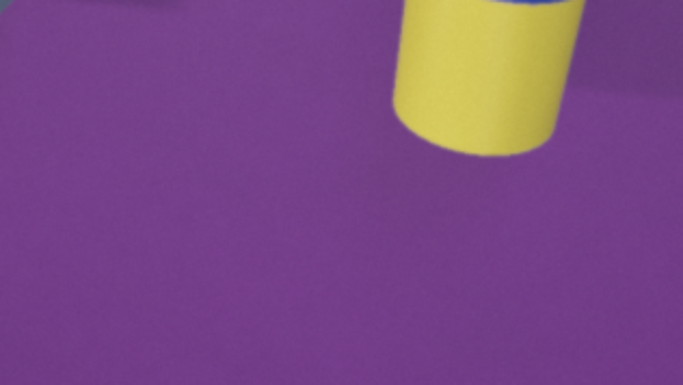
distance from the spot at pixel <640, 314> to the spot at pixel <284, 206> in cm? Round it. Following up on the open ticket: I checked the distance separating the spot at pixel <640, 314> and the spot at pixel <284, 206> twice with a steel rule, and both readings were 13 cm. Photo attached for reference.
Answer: 13 cm
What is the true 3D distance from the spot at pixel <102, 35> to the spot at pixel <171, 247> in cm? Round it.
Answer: ~8 cm
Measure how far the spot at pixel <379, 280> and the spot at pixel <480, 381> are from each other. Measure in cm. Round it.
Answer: ~6 cm
